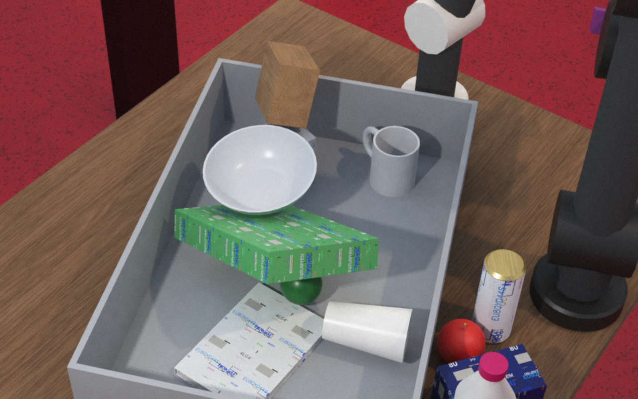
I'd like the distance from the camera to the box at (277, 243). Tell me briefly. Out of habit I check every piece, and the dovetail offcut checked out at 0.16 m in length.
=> Around 1.31 m.
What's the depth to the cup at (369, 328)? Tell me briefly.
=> Depth: 1.36 m.
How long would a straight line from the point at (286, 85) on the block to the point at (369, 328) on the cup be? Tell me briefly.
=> Around 0.38 m, point to point.
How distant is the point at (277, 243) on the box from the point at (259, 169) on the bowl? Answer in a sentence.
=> That's roughly 0.23 m.
